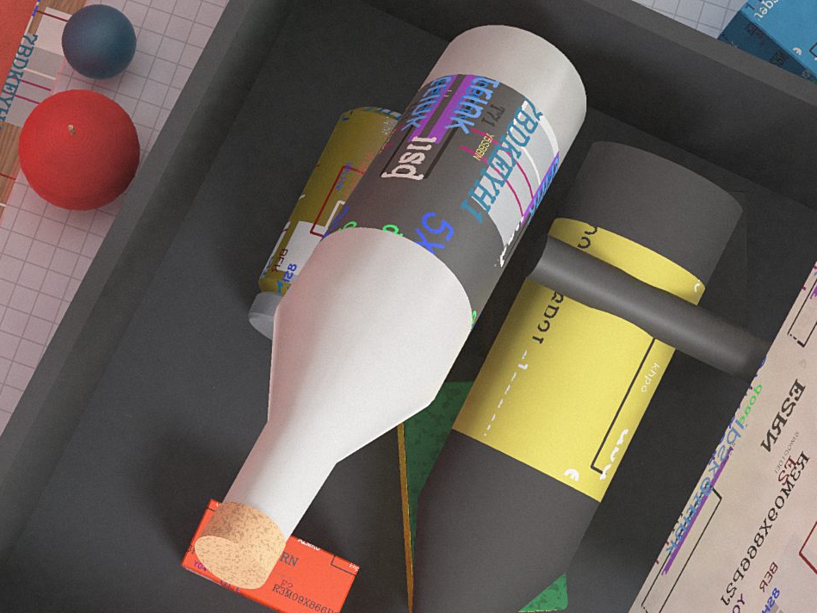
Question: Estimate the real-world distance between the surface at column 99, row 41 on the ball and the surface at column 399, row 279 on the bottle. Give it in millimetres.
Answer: Between the surface at column 99, row 41 on the ball and the surface at column 399, row 279 on the bottle, the distance is 268mm.

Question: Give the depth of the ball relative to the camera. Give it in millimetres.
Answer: The depth at the ball is 834mm.

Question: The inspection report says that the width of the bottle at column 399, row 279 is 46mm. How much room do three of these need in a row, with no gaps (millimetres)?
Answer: It works out to 138mm.

